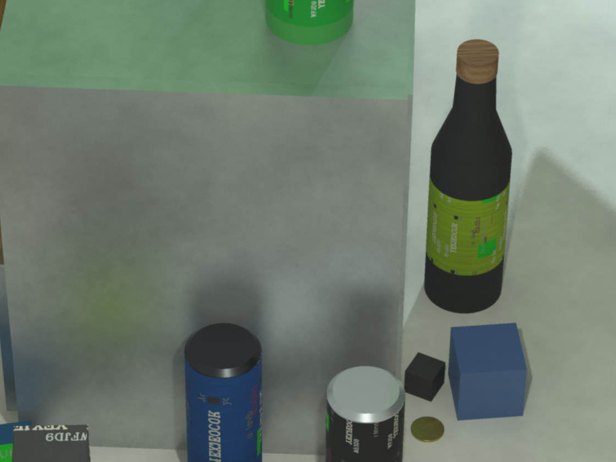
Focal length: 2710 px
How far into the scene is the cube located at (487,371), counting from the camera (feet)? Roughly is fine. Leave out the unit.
6
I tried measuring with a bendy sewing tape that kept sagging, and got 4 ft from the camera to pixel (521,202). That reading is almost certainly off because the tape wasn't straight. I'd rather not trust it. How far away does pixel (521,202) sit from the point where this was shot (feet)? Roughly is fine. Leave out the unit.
7
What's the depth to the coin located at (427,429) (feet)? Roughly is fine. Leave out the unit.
6
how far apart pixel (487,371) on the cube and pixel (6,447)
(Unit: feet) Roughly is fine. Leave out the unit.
1
